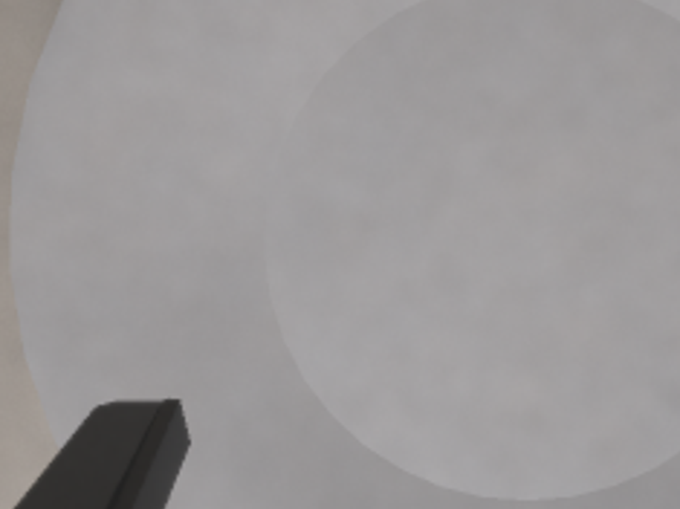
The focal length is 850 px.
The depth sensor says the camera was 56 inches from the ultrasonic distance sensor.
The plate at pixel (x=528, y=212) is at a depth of 7 inches.
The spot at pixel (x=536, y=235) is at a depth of 7 inches.
